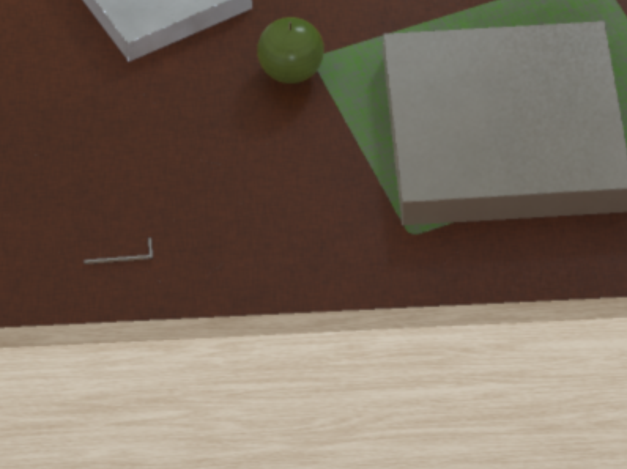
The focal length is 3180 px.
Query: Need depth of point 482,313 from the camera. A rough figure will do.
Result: 2.5 m
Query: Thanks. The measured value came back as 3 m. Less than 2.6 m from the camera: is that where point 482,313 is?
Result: No
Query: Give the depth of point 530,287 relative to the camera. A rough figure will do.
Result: 3.7 m
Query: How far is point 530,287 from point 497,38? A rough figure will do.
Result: 0.4 m
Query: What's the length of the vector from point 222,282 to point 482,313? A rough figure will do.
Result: 0.7 m
